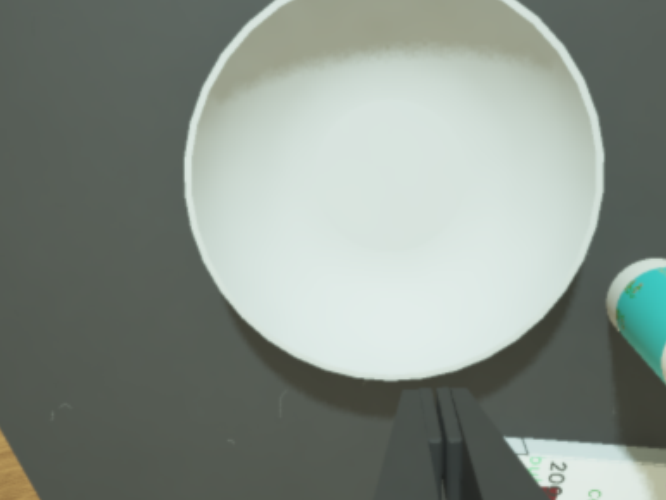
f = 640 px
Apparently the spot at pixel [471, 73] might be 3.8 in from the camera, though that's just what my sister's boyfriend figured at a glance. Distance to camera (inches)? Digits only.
12

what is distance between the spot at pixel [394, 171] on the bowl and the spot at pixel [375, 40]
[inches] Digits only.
2.5

